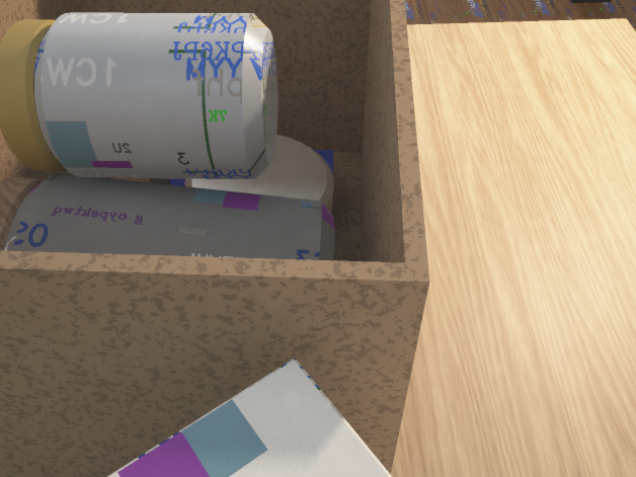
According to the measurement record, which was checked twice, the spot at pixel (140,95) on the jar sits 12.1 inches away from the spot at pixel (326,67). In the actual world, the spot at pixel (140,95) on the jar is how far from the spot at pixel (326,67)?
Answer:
12.1 inches.
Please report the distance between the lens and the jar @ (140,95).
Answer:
About 11.4 inches.
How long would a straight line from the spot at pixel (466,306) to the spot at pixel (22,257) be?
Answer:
About 15.5 inches.
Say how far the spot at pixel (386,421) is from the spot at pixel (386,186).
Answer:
About 3.9 inches.
